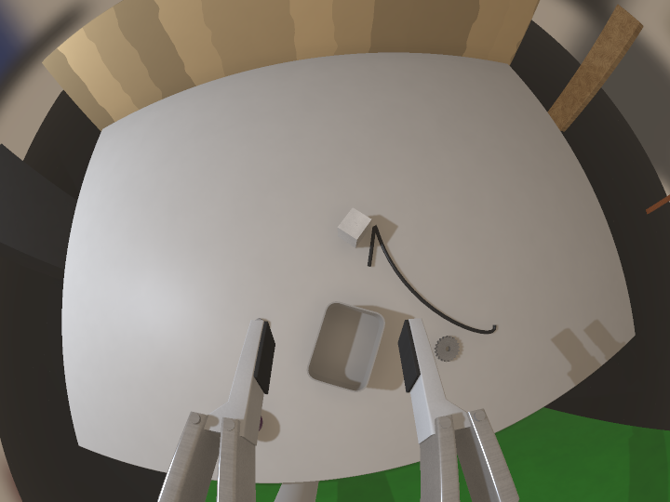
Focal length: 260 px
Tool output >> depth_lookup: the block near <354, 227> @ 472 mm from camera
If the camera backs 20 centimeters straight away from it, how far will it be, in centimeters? 67.2 centimeters
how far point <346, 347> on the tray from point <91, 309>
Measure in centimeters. 66.1 centimeters
